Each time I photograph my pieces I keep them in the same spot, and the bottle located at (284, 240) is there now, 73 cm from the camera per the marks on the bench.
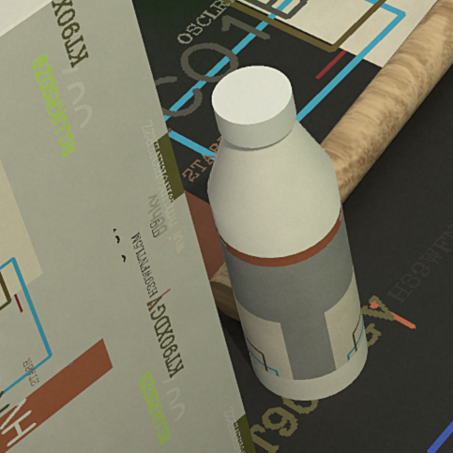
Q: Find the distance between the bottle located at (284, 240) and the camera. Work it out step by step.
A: Distance ≈ 73.0 cm (your figure)
No estimate is needed, so the answer is 73.0 cm.
